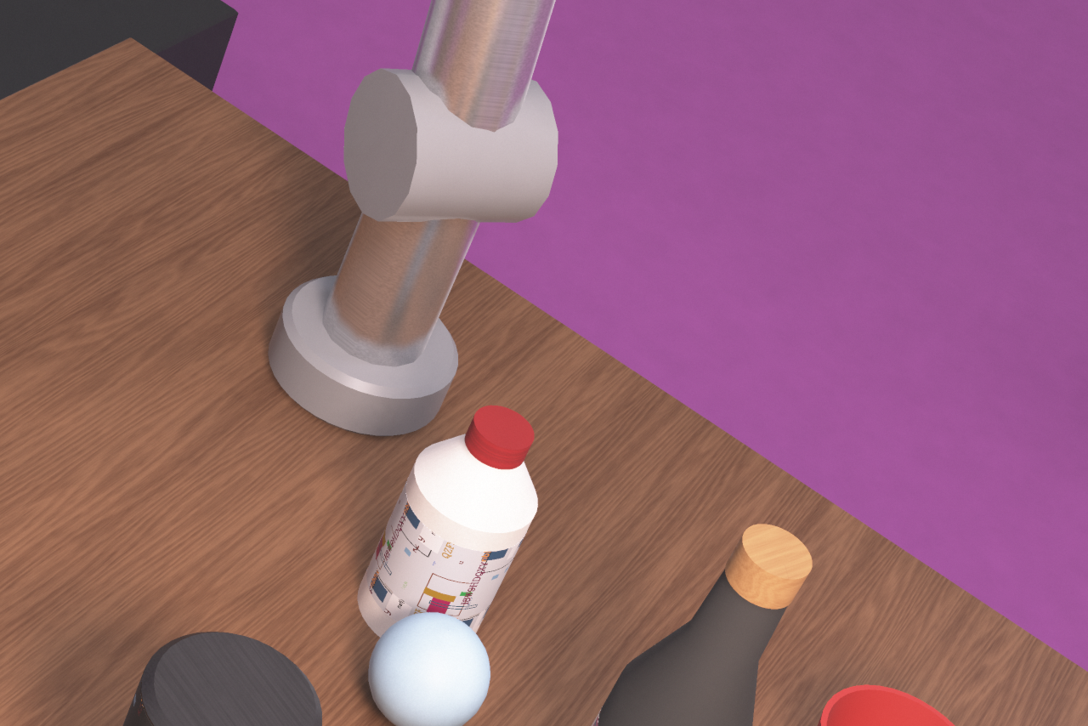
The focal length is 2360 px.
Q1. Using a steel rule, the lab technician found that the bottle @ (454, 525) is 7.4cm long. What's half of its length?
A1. 3.7cm

